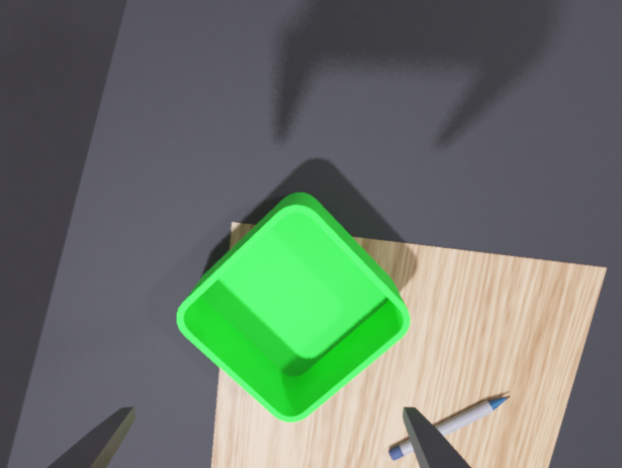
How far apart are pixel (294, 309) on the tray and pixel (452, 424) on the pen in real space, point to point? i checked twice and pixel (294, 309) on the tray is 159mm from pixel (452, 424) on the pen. You said it's 159mm.
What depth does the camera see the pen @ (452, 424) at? 354mm from the camera.
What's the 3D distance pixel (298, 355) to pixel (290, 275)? It comes to 66mm.
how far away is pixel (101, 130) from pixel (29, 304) It comes to 1159mm.
